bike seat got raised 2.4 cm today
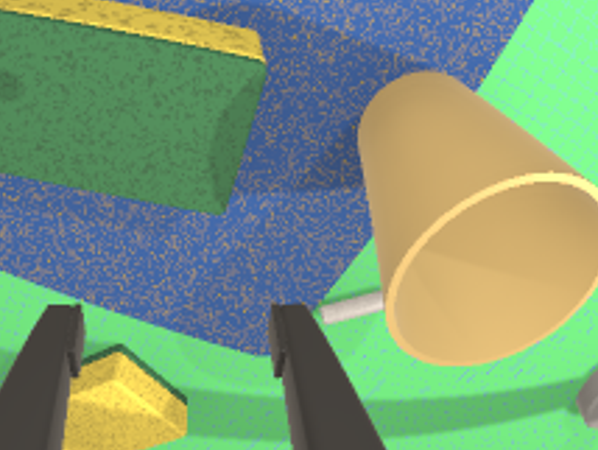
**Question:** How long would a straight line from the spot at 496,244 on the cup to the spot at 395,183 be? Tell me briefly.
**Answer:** About 7.2 cm apart.

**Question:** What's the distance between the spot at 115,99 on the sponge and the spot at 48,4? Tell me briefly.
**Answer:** Around 4.5 cm.

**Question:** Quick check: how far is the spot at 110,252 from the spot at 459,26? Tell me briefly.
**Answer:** approx 20.1 cm

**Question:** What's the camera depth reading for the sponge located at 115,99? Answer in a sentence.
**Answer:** The camera is 19.6 cm from the sponge located at 115,99.

